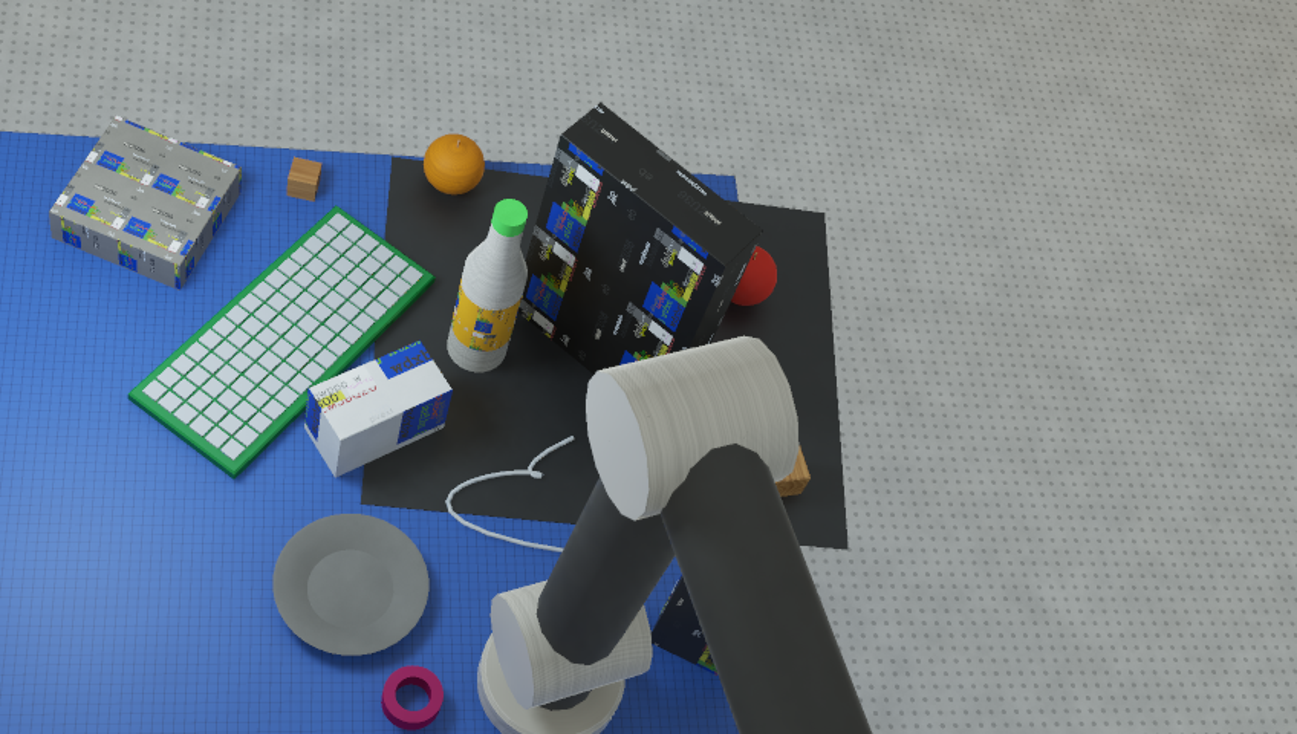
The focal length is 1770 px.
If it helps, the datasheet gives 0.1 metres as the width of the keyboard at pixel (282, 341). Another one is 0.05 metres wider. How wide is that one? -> 0.15 metres
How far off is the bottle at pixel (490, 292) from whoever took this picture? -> 1.33 metres
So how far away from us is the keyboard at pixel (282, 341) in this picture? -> 1.39 metres
